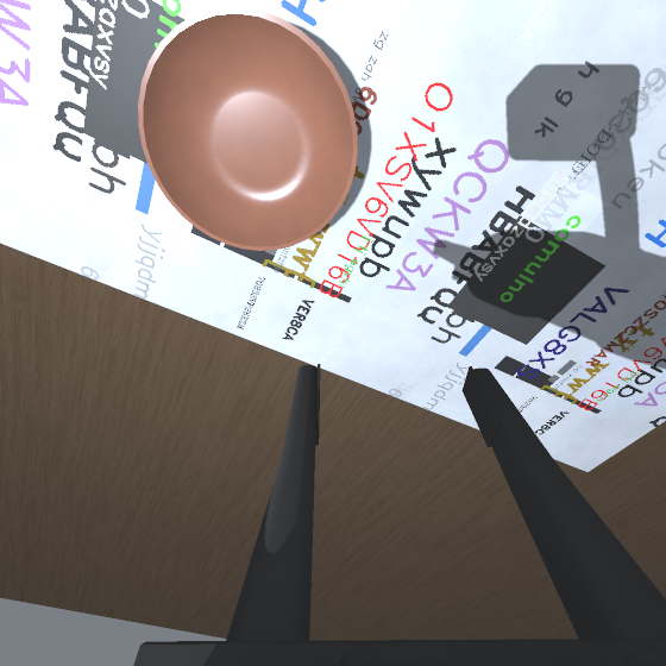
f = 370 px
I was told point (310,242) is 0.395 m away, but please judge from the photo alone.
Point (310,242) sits 0.31 m from the camera.
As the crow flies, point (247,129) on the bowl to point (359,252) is 0.123 m.
